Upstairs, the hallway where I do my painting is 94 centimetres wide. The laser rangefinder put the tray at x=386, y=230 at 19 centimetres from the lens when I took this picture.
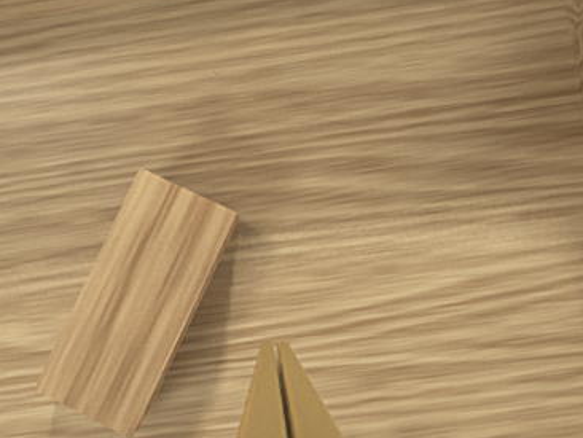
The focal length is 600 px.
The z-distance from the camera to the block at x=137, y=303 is 16 centimetres.
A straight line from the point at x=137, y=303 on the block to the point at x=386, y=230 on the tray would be 8 centimetres long.
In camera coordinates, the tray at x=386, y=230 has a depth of 19 centimetres.
